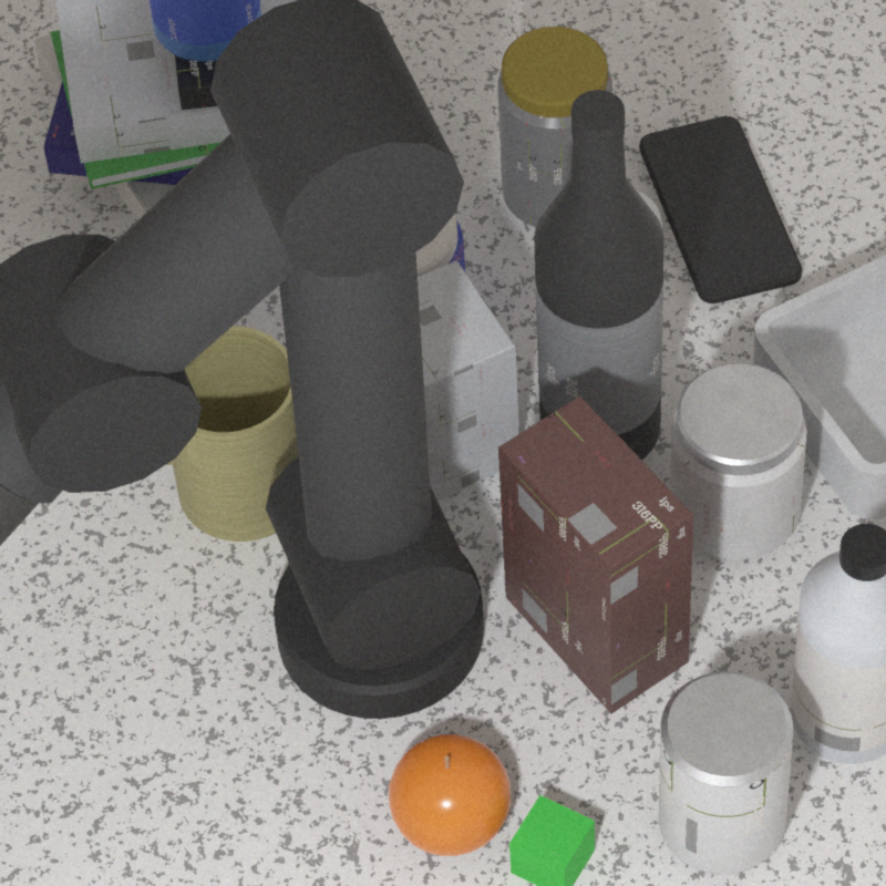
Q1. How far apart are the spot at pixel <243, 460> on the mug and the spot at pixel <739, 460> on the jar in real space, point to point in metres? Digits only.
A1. 0.29

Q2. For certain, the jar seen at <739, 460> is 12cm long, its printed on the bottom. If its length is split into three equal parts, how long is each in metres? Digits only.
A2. 0.04

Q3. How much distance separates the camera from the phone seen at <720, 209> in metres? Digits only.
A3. 2.2

